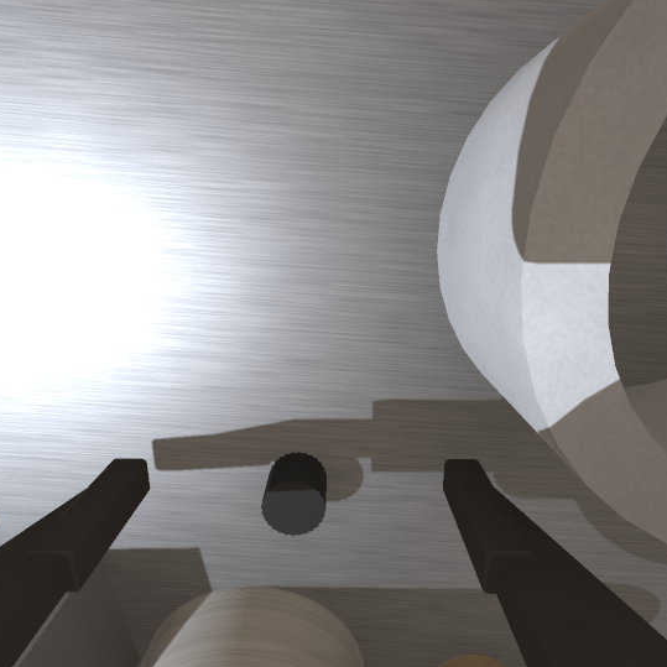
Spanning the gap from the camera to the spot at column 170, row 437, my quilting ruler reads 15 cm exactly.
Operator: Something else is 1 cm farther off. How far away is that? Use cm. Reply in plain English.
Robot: Going by the figure you gave, it's 16 cm.
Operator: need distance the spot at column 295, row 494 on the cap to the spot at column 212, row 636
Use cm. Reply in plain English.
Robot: Between the spot at column 295, row 494 on the cap and the spot at column 212, row 636, the distance is 6.3 cm.
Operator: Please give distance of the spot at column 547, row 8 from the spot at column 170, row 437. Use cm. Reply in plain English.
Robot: Taking depth into account, the spot at column 547, row 8 and the spot at column 170, row 437 are 17.5 cm apart.
